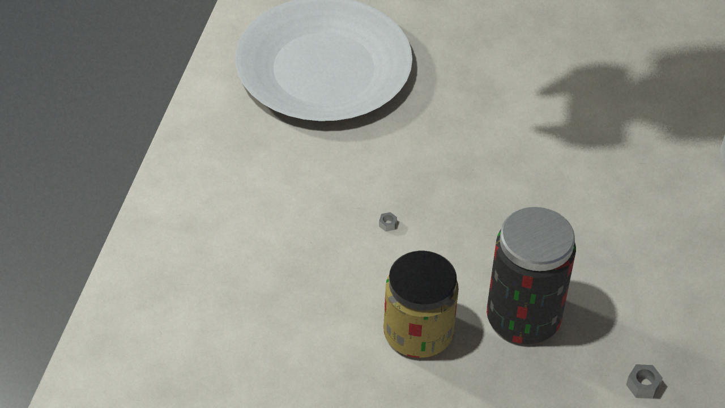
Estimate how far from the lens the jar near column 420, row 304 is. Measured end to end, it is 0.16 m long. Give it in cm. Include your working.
Actual size = 16.0 cm (given)
Edges: (414, 357), (426, 251)
Size in the image = sqrt((426 - 414)^2 + (357 - 251)^2) = 107 px
Focal length ≈ 1510 px
Depth = focal length * actual size / size in the image = 1510 * 16.0 / 107 = 225.8 cm
